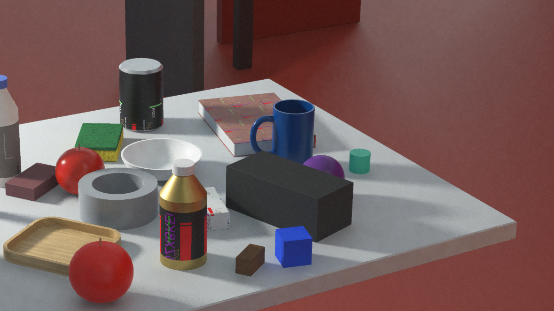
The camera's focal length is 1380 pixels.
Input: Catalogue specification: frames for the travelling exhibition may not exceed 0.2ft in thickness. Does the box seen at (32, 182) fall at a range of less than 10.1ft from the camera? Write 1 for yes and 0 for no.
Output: 1
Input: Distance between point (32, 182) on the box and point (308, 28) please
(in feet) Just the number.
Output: 11.5
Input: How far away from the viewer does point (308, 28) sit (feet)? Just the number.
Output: 18
